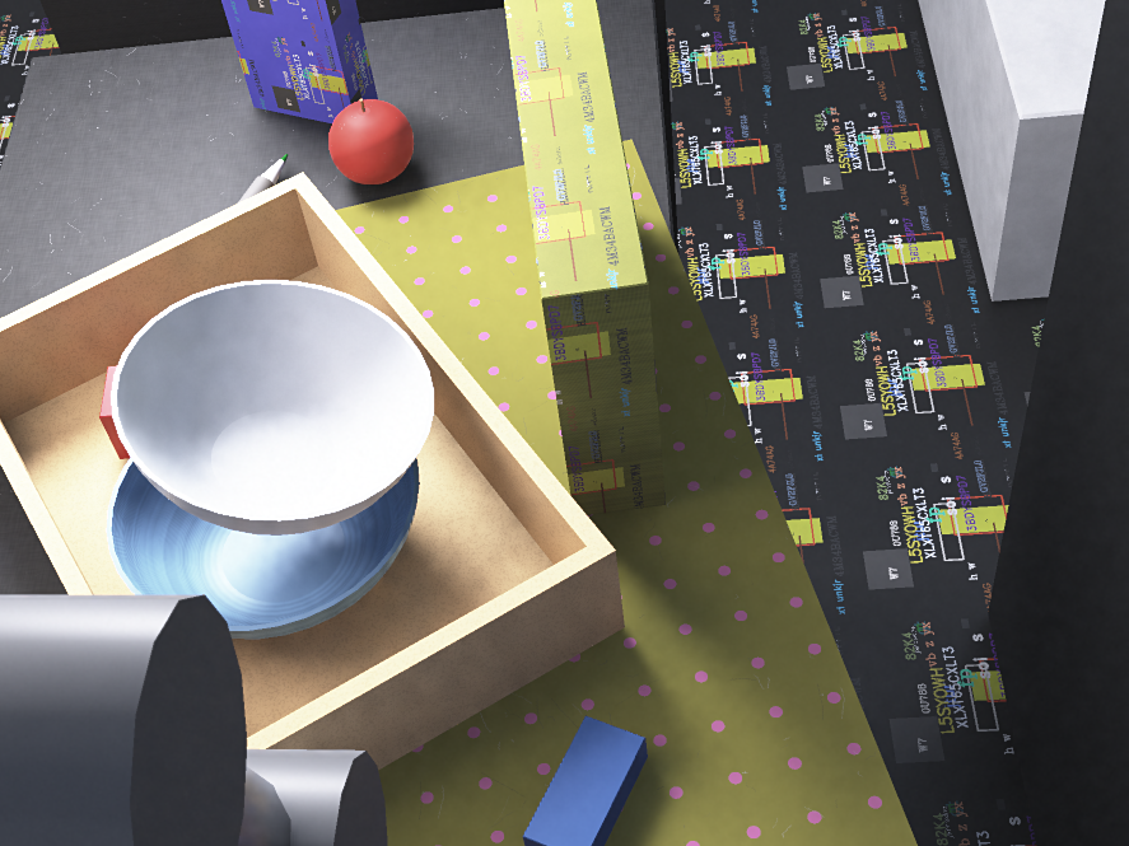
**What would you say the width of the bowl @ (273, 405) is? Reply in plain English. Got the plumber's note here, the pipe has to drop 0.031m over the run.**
Measured across, the bowl @ (273, 405) comes to 0.178m.

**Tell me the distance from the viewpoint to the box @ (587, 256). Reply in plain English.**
The box @ (587, 256) sits 0.857m from the camera.

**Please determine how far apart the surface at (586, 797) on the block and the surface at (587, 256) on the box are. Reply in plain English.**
Measured point to point, the surface at (586, 797) on the block and the surface at (587, 256) on the box are 0.279m apart.

